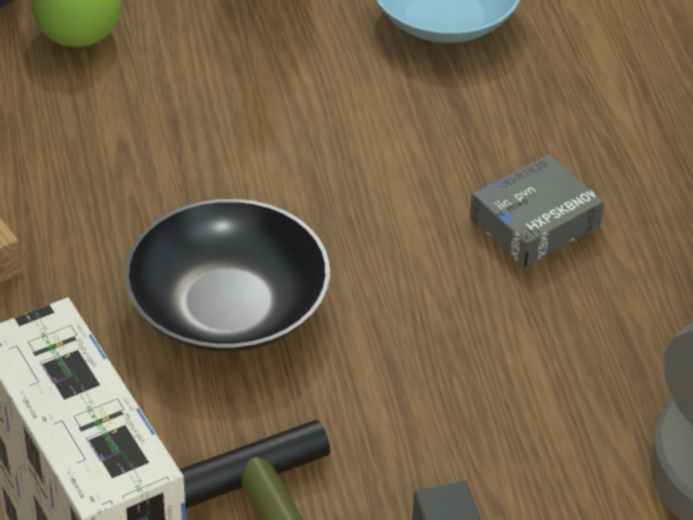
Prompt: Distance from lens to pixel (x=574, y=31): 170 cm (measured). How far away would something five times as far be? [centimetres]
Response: 850 cm

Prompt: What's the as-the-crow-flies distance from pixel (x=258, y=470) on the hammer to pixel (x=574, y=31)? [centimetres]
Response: roughly 55.9 cm

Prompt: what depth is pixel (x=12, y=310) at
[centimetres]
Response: roughly 146.3 cm

